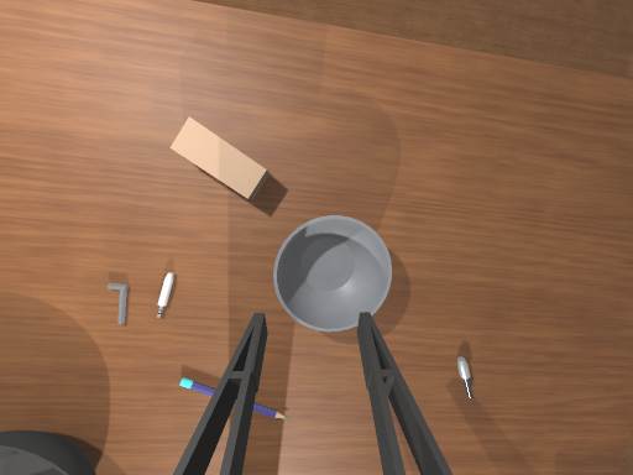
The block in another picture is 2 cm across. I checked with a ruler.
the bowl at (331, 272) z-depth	26 cm
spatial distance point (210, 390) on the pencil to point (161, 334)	8 cm
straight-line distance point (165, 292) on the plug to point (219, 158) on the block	14 cm
